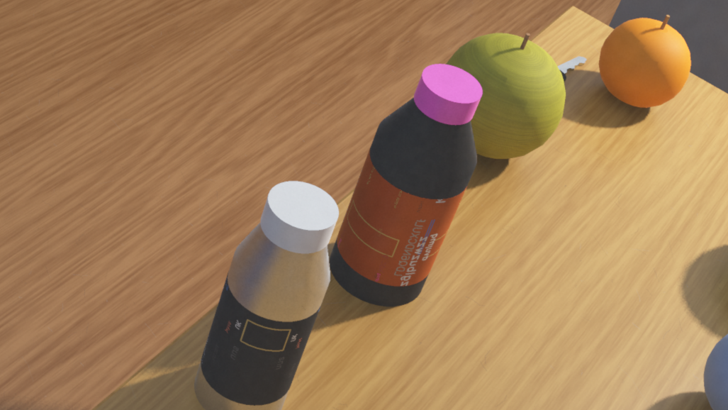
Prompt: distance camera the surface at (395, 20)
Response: 2400 mm

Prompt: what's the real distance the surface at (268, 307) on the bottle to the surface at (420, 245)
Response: 131 mm

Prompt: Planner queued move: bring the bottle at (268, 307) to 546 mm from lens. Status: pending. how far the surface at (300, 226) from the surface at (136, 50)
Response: 1600 mm

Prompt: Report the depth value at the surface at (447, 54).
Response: 2365 mm

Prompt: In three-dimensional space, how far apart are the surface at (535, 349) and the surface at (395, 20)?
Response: 1716 mm

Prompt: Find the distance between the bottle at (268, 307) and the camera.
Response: 586 mm

